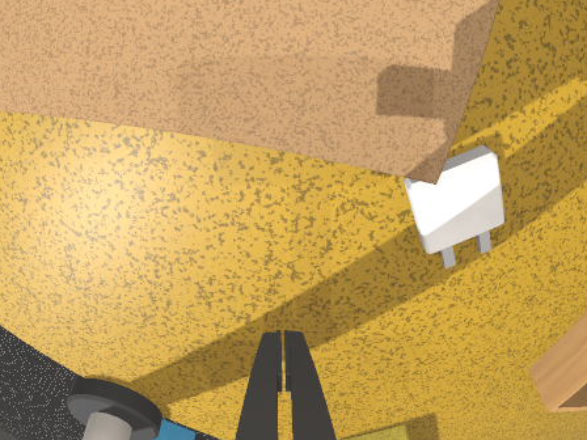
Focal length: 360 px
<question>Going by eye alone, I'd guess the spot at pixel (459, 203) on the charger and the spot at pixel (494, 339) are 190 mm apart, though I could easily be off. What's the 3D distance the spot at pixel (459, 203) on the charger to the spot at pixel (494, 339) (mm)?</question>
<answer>148 mm</answer>
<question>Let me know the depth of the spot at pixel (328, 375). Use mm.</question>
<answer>245 mm</answer>
